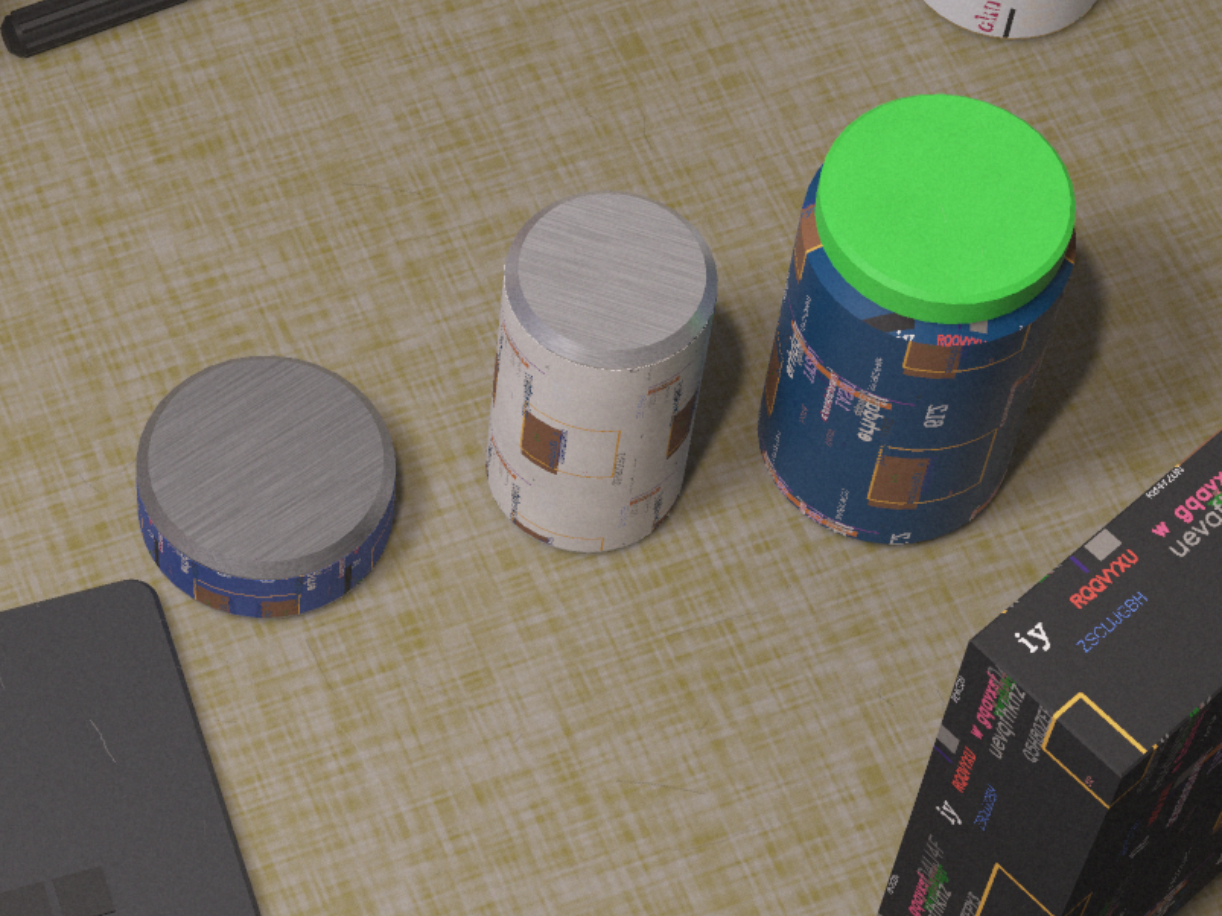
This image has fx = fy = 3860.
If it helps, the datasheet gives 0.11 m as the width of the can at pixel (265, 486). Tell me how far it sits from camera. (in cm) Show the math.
Actual size ≈ 11.0 cm (as stated)
Endpoints: (137, 487), (394, 487)
Size in pixels = 394 - 137 = 257 px
Distance from the camera = focal length · actual size / size in pixels = 3860 · 11.0 / 257 = 165.2 cm
